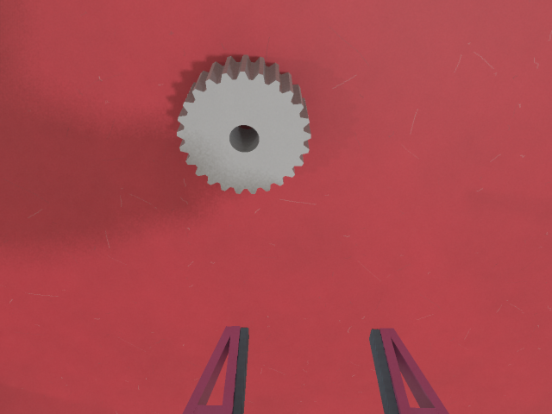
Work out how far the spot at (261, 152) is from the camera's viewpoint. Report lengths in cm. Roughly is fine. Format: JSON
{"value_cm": 16}
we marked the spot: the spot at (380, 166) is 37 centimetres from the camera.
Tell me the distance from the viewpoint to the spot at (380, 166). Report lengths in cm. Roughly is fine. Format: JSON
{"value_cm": 37}
